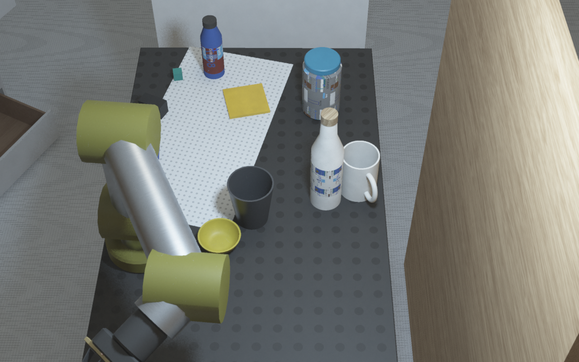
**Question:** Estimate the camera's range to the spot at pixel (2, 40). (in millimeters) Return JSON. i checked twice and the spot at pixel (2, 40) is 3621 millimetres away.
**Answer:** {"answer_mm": 3621}

